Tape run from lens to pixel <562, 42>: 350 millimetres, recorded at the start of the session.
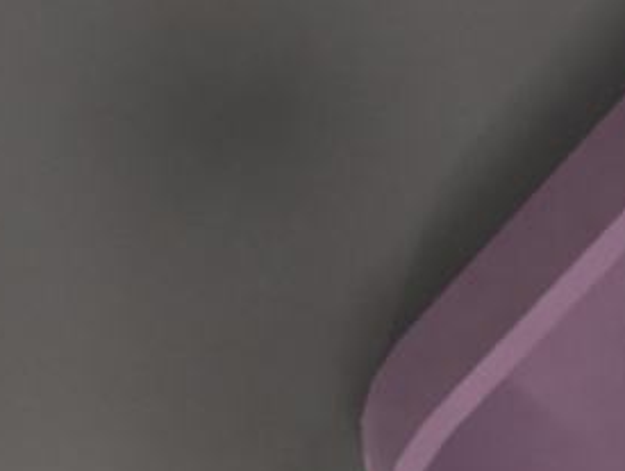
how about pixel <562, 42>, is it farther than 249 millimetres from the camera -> Yes.
